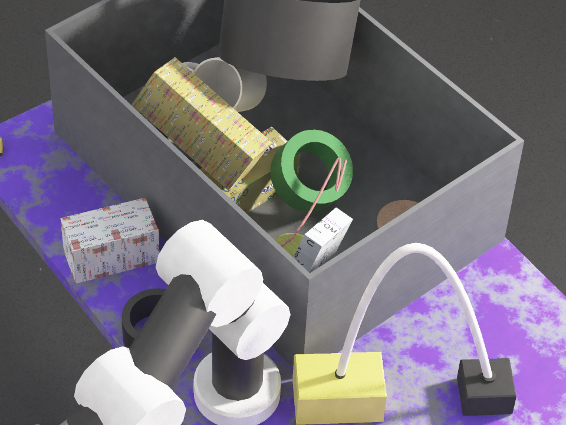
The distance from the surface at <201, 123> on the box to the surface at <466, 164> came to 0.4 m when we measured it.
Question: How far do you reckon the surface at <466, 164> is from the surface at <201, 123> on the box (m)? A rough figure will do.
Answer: Straight line: 0.4 m.

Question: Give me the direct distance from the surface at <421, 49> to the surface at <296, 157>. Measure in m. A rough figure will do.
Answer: Straight line: 1.3 m.

